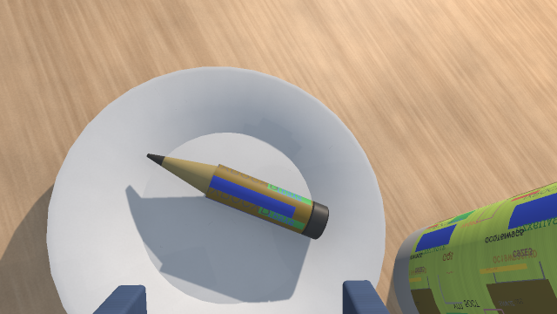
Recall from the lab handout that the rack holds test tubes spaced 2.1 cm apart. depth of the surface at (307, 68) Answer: Roughly 23.6 cm
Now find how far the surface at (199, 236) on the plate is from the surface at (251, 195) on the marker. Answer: Roughly 3.4 cm
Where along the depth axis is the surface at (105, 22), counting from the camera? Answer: Roughly 21.3 cm
